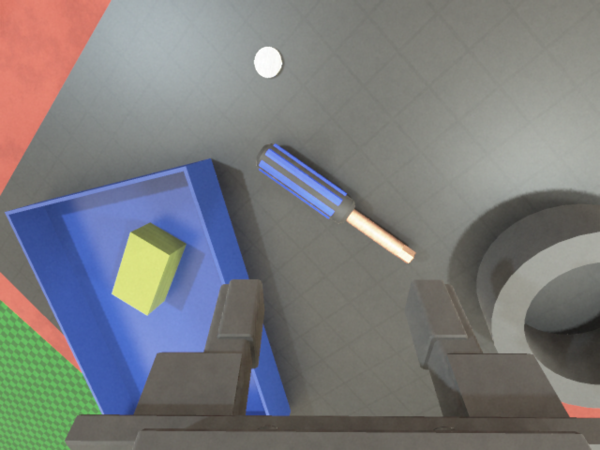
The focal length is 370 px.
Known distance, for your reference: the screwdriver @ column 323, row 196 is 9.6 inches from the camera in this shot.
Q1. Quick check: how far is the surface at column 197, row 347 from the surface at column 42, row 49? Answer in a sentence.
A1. It comes to 10.9 inches.

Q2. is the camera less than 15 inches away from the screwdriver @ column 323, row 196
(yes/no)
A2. yes

